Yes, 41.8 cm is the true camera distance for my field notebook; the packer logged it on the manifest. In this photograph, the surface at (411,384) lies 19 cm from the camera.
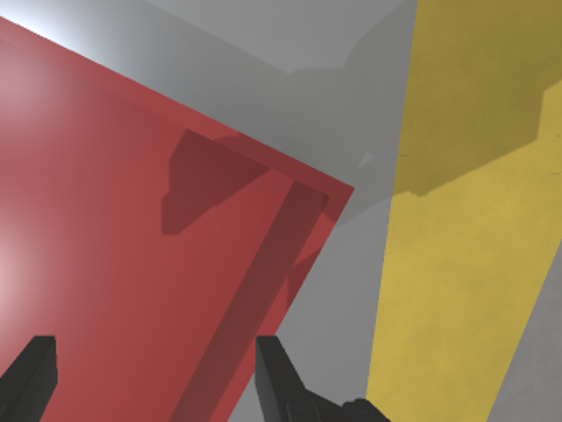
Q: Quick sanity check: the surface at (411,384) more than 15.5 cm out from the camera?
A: Yes.
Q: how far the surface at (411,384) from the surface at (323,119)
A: Approximately 11.2 cm.
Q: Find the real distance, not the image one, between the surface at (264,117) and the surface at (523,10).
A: Approximately 9.5 cm.
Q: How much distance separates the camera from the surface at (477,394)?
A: Approximately 19.8 cm.
